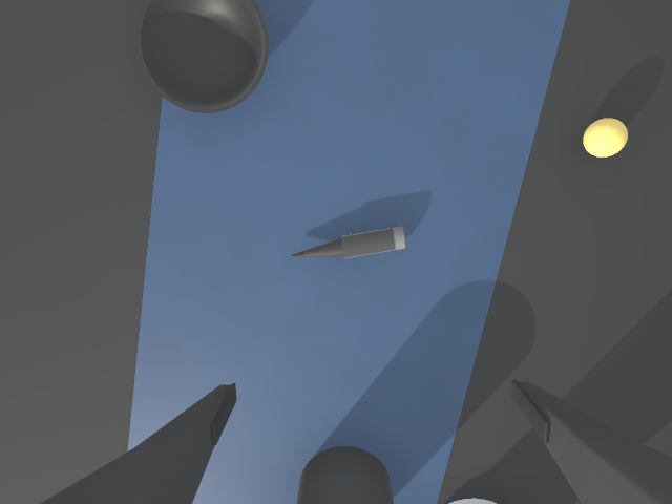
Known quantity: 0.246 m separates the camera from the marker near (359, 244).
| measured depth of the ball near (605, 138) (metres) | 0.227 |
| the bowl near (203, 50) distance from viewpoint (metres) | 0.236 |
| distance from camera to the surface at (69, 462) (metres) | 0.292 |
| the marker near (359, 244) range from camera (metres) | 0.246 |
